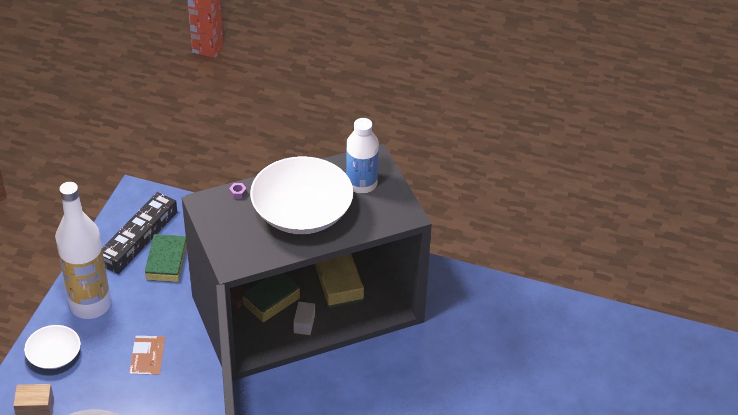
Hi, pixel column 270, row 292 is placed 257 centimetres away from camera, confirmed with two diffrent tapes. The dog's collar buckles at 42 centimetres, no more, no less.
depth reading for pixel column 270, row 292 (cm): 257
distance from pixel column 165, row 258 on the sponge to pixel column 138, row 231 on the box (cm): 8
